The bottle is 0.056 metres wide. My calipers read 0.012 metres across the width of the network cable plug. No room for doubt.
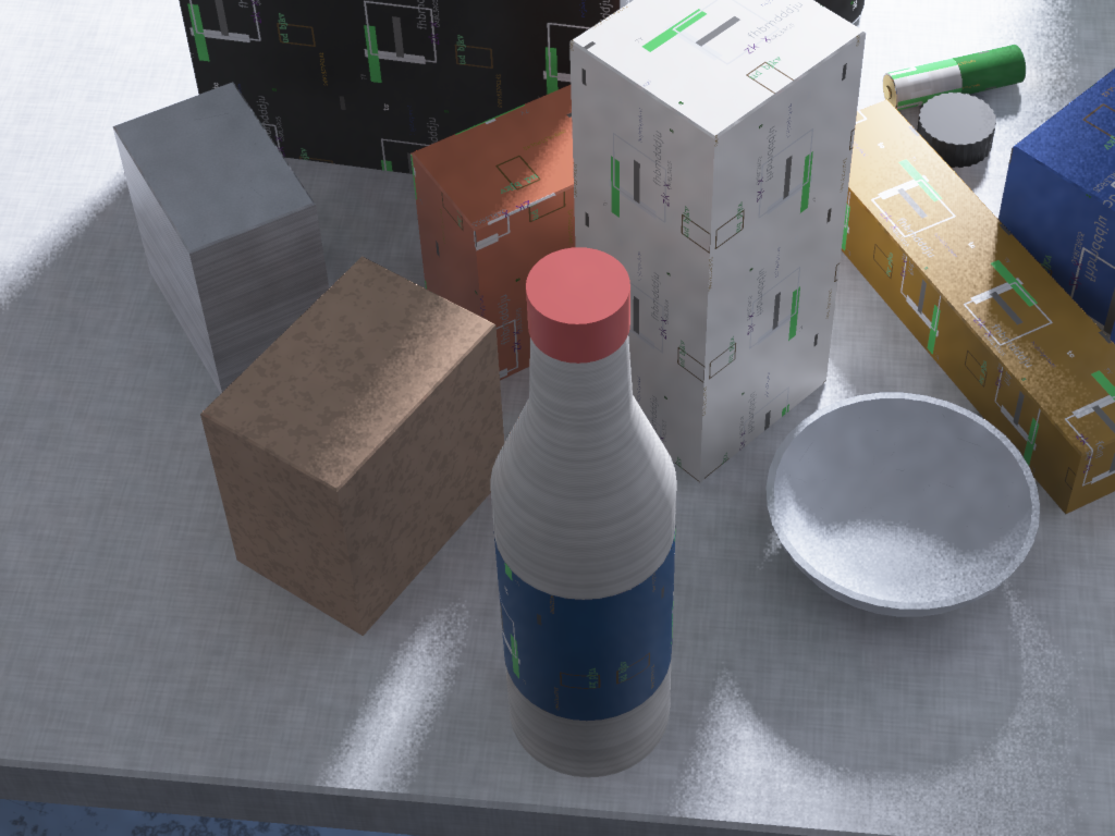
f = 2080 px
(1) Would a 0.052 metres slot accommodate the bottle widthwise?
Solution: No
